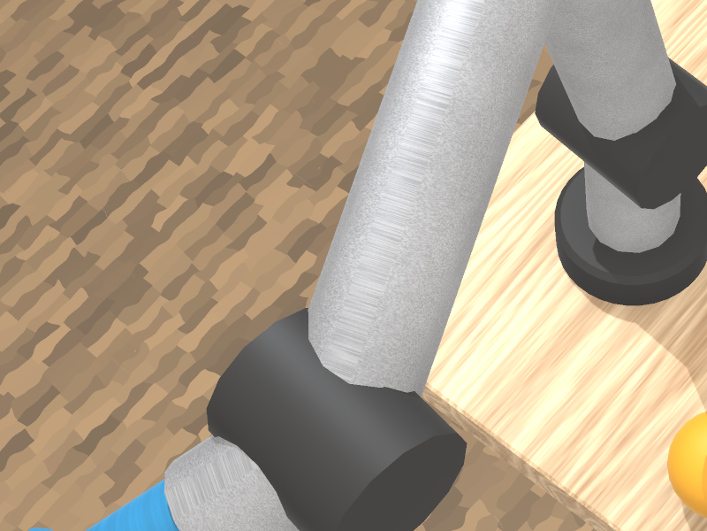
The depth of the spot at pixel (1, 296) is 2.07 metres.
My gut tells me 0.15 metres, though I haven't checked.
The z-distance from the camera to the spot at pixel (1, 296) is 2.07 metres.
